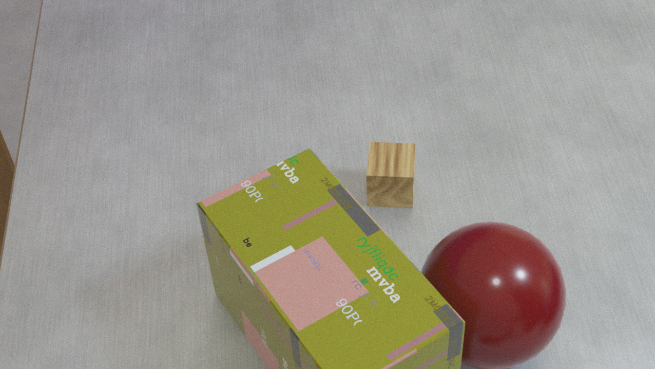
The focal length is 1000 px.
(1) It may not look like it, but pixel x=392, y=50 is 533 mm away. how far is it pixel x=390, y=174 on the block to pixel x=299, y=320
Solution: 117 mm
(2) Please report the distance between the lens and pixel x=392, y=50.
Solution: 533 mm
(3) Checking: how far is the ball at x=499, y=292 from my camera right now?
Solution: 361 mm
